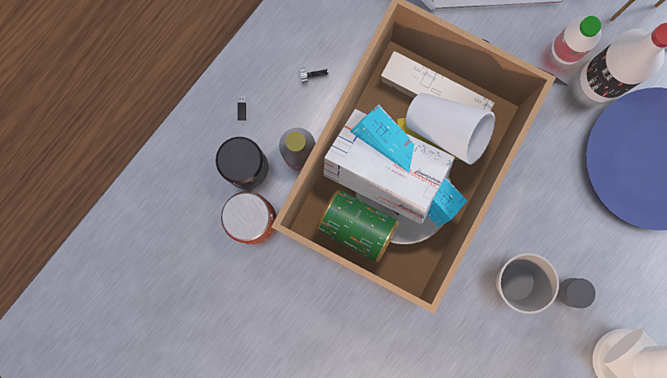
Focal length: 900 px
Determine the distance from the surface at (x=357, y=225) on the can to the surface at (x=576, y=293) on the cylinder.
It's about 1.2 feet.

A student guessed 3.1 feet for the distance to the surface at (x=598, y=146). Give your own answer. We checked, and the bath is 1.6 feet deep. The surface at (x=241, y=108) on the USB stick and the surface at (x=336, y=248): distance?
I get 0.9 feet.

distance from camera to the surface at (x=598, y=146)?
It's roughly 4.9 feet from the lens.

